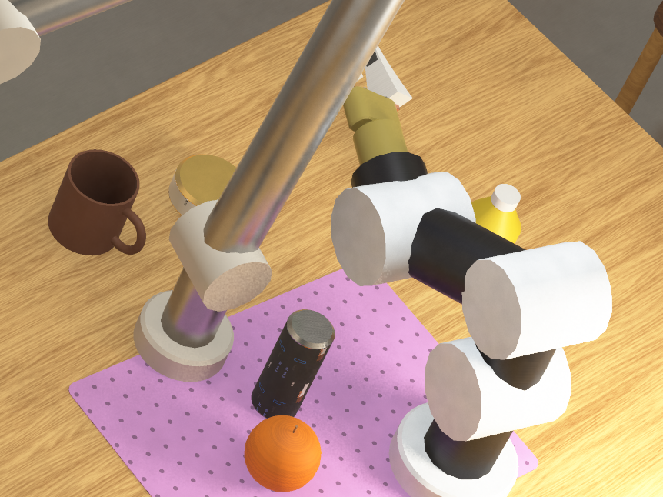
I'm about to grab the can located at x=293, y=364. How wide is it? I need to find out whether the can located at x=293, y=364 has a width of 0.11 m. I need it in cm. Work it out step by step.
Distance from the camera ≈ 383.1 cm
Edge pixels: (271, 354), (315, 376)
Size in pixels = sqrt((315 - 271)^2 + (376 - 354)^2) = 49 px
Focal length ≈ 3640 px
Real size = distance from the camera * size in pixels / focal length = 383.1 * 49 / 3640 = 5.2 cm
